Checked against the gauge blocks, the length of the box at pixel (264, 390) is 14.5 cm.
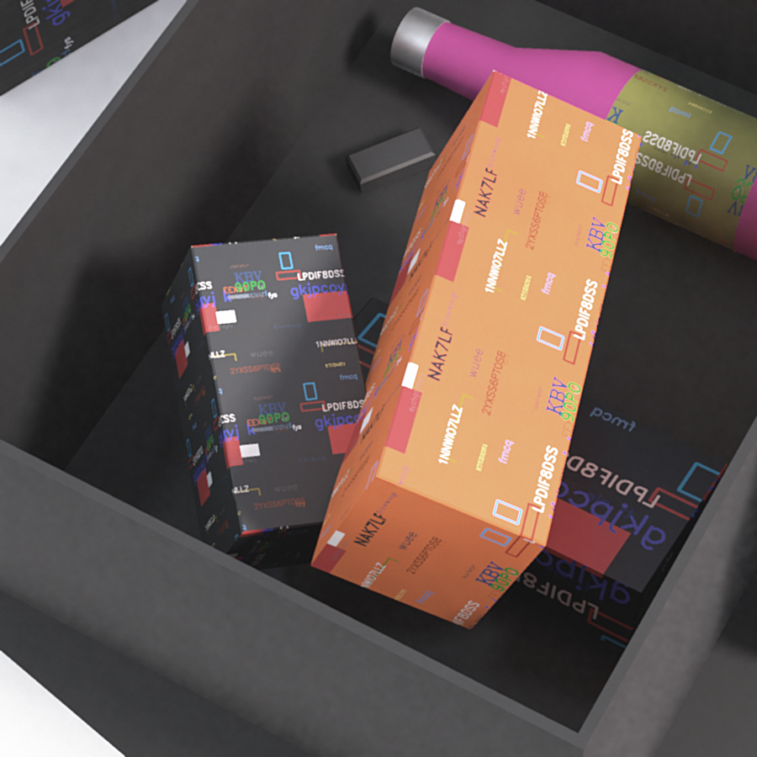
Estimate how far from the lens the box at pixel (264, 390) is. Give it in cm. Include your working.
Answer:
Physical size = 14.5 cm, as given
Opposite edges: (245, 242), (300, 563)
Apparent size = sqrt((300 - 245)^2 + (563 - 242)^2) = 326 px
Focal length: about 2420 px
Depth = focal length * physical size / apparent size = 2420 * 14.5 / 326 = 107.6 cm
